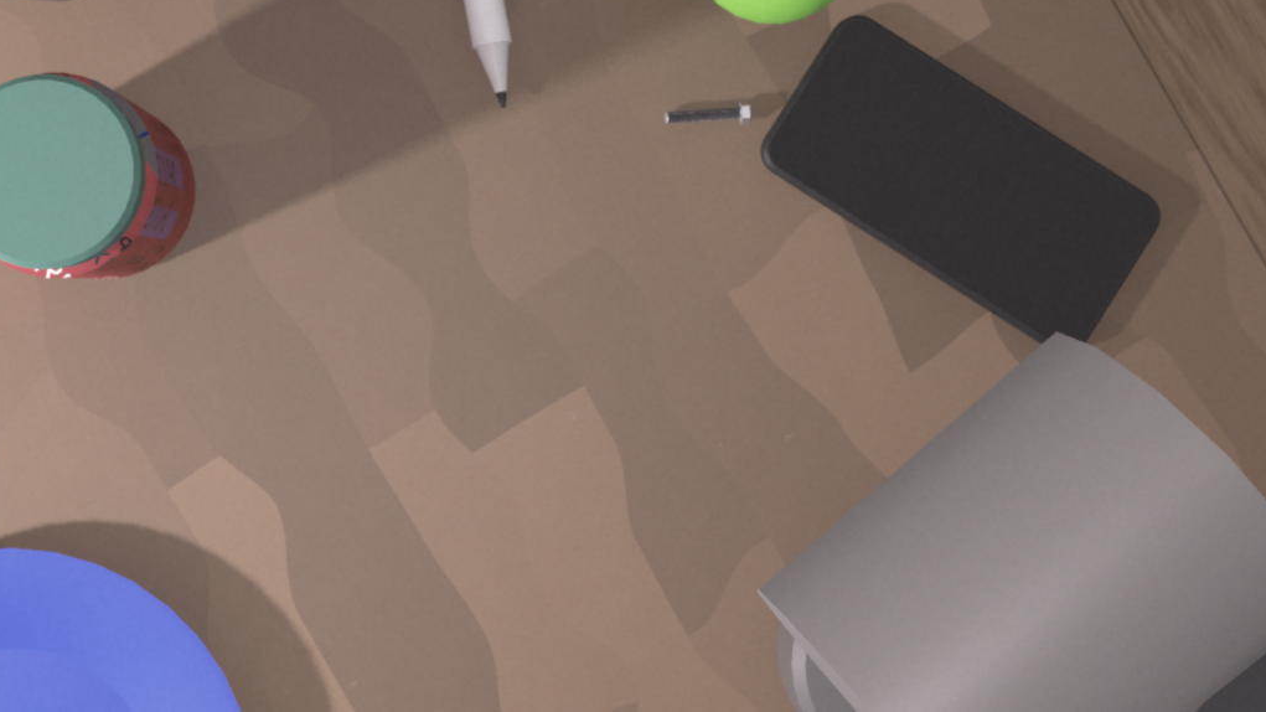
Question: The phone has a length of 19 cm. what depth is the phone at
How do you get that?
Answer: True size ≈ 19.0 cm (as stated)
Endpoints: (799, 81), (1121, 286)
Size in the image = √((1121 − 799)² + (286 − 81)²) = 382 px
Focal length ≈ 1860 px
Depth = focal length × true size ÷ size in the image = 1860 × 19.0 ÷ 382 = 92.5 cm
